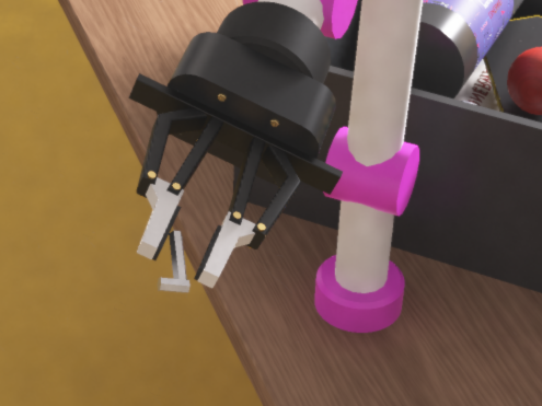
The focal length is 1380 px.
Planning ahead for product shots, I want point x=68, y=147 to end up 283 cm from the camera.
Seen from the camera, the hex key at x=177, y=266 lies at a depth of 74 cm.
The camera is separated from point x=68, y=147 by 255 cm.
